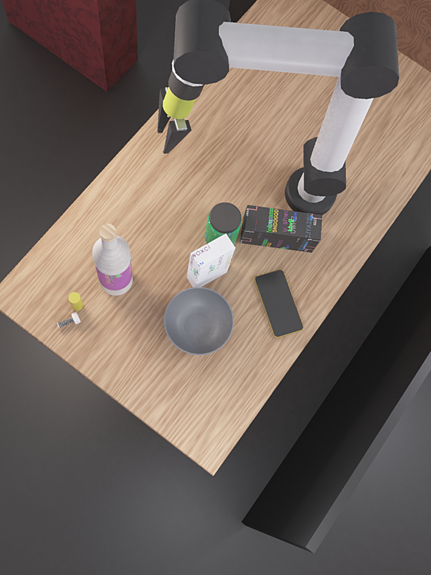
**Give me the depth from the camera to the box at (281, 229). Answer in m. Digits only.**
1.5

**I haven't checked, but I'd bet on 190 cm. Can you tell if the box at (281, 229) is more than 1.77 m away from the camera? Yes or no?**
no

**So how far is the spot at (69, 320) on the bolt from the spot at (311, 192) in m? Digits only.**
0.61

